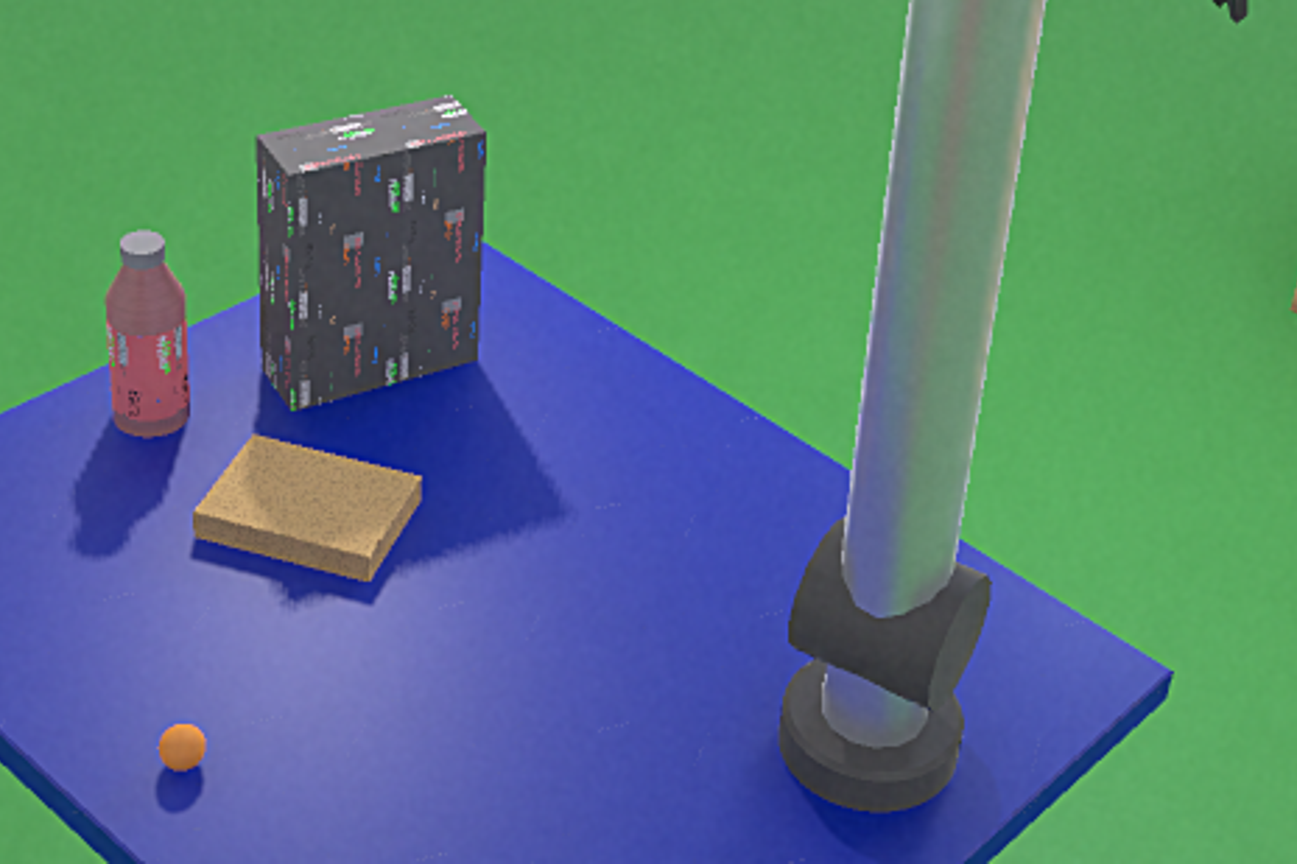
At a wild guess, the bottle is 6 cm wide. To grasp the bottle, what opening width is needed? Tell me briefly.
The width of the bottle is 5 cm.
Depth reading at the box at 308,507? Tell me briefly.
Relative to the camera, the box at 308,507 sits at a depth of 158 cm.
